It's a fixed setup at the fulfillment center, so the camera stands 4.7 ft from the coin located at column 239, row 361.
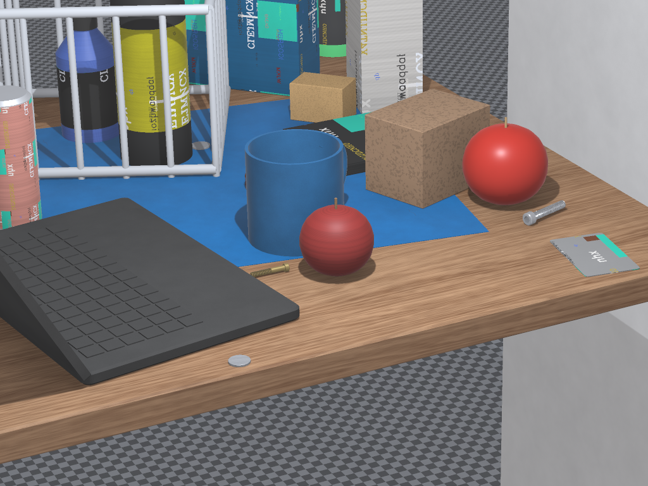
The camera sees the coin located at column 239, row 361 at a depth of 4.7 ft.
